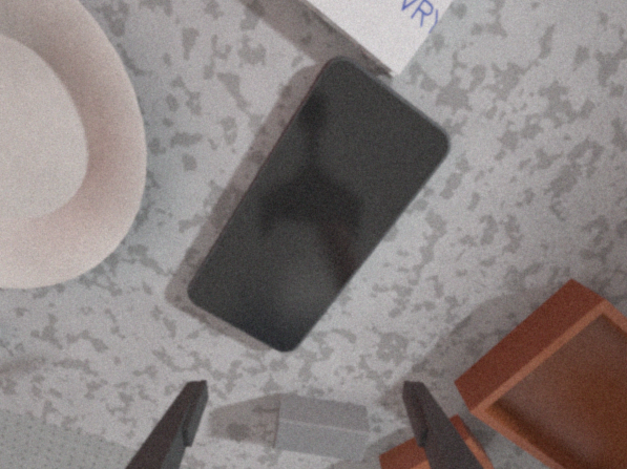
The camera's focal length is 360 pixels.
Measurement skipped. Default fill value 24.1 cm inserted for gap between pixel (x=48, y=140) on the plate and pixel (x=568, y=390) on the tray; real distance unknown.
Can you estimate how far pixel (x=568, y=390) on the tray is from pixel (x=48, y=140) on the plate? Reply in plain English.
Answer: The distance is about 32.1 cm.
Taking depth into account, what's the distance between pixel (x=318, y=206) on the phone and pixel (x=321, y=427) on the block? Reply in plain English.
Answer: I'd say 12.8 cm.
